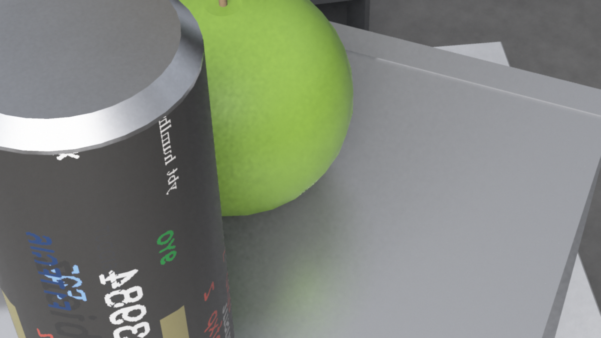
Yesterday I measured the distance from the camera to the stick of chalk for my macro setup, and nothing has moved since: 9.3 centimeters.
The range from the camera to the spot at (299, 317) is 32.5 centimeters.
